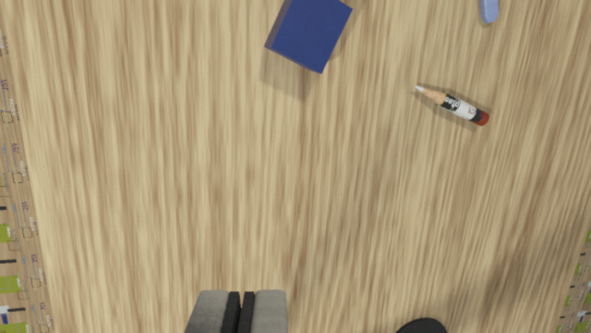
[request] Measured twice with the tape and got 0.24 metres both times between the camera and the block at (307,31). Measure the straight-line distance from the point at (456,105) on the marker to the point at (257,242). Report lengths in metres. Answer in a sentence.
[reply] A string stretched from the point at (456,105) on the marker to the point at (257,242) would measure 0.192 metres.
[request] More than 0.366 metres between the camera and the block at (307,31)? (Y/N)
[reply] N.
